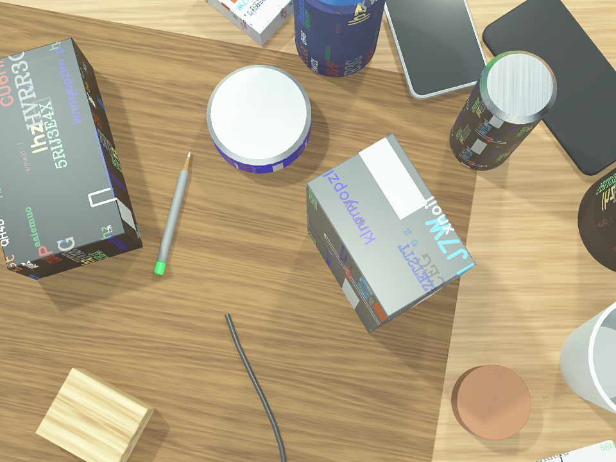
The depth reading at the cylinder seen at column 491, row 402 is 62.4 centimeters.
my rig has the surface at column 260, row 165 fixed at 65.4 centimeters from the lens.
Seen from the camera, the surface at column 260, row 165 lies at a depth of 65.4 centimeters.
